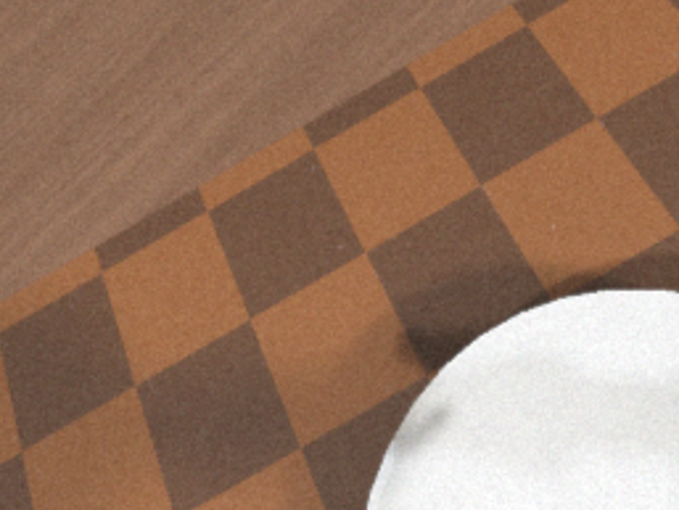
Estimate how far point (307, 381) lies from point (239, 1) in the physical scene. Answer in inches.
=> About 7.4 inches
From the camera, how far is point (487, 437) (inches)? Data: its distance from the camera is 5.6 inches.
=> 5.6 inches
